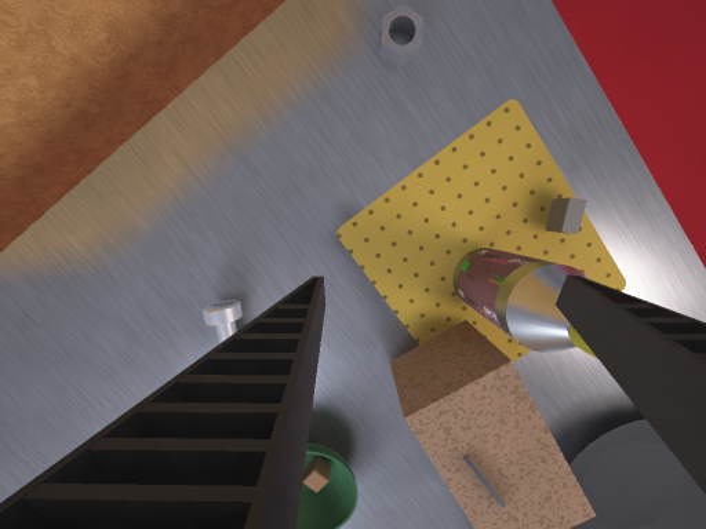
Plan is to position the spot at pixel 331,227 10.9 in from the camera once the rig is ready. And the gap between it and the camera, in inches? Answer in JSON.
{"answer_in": 12.8}
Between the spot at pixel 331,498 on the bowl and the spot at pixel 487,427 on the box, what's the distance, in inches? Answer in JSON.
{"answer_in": 9.3}
